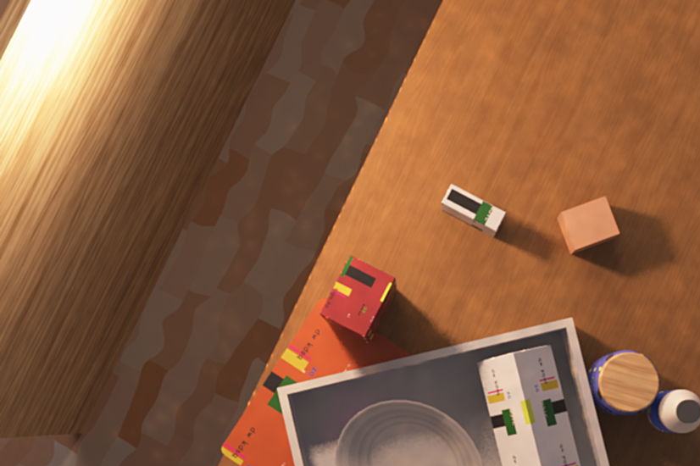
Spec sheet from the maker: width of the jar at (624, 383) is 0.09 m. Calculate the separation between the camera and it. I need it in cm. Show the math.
True size ≈ 9.0 cm (given)
Endpoints: (590, 391), (658, 374)
Size in pixels = √((658 − 590)² + (391 − 374)²) = 70 px
Focal length ≈ 1500 px
Depth = focal length × true size ÷ size in pixels = 1500 × 9.0 ÷ 70 = 192.9 cm
